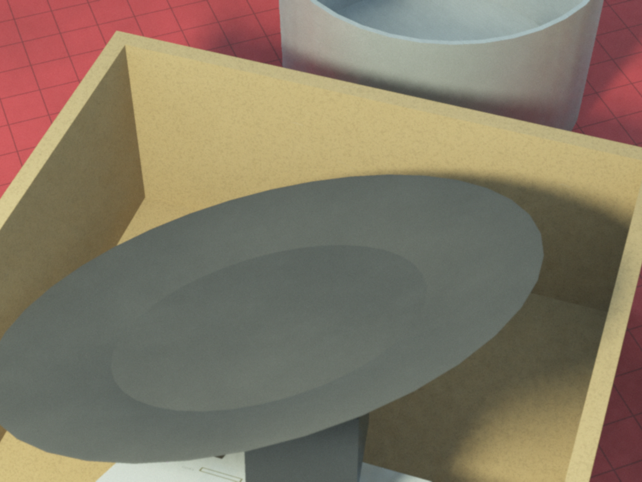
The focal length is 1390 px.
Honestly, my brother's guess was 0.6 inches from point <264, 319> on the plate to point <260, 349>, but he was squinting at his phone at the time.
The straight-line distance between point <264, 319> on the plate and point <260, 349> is 1.1 inches.
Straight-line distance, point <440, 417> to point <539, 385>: 2.3 inches.
